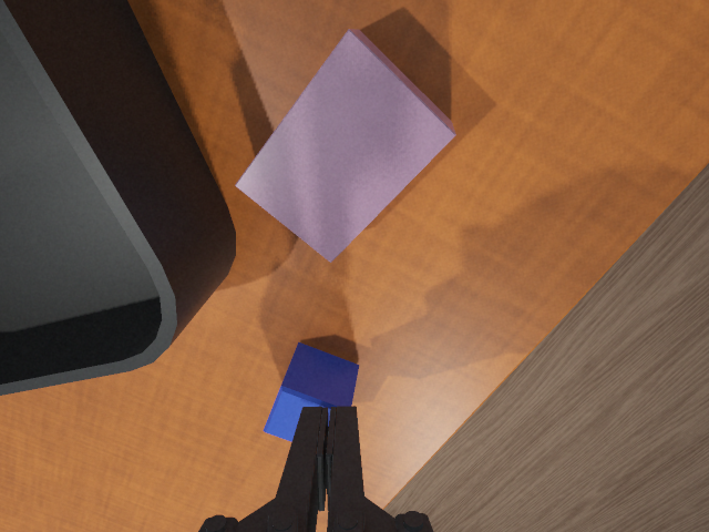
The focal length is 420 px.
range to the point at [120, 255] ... 0.163 metres
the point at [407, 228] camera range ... 0.144 metres
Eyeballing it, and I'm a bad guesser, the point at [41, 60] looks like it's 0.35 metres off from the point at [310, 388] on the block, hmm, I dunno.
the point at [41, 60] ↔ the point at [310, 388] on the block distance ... 0.122 metres
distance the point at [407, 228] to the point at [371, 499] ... 0.156 metres
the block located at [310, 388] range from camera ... 0.156 metres
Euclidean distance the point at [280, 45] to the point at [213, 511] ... 0.249 metres
